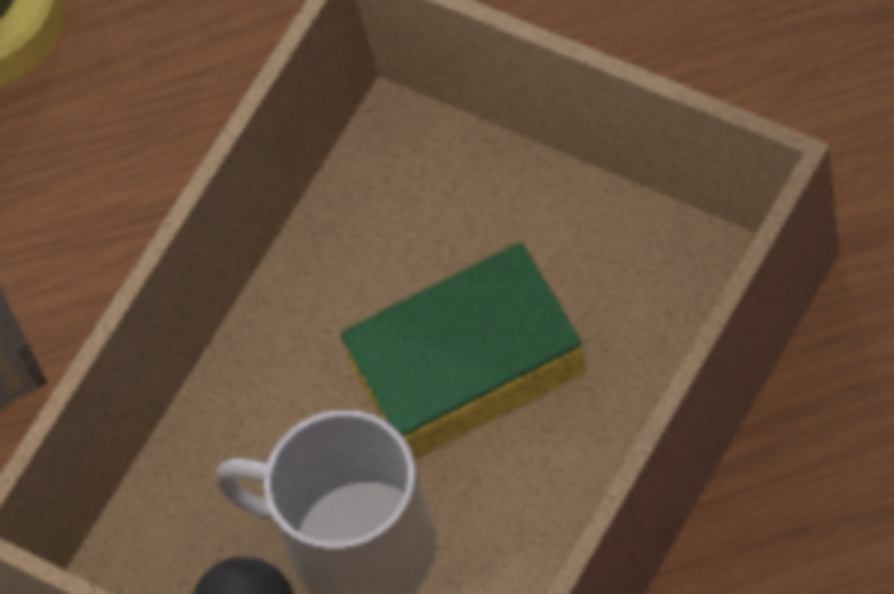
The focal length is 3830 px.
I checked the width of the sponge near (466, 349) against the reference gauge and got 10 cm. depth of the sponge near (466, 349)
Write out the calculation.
Physical span = 10.0 cm (your figure)
Endpoints: (432, 285), (496, 414)
Apparent span = √((496 − 432)² + (414 − 285)²) = 144 px
Distance from the camera = focal length × physical span / apparent span = 3830 × 10.0 / 144 = 266.0 cm
